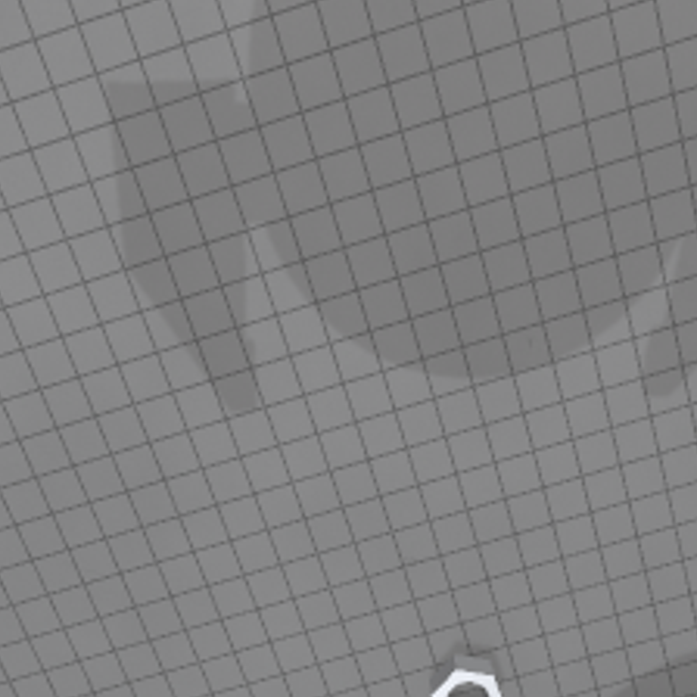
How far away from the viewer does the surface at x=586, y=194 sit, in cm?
20.3 cm
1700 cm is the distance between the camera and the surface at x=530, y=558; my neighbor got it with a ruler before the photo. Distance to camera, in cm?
I think there's been a mix-up: it looks like 21.5 cm, not 1700 cm.
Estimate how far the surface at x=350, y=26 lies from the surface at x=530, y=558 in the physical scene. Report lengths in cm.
12.2 cm
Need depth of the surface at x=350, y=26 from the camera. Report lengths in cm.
20.1 cm
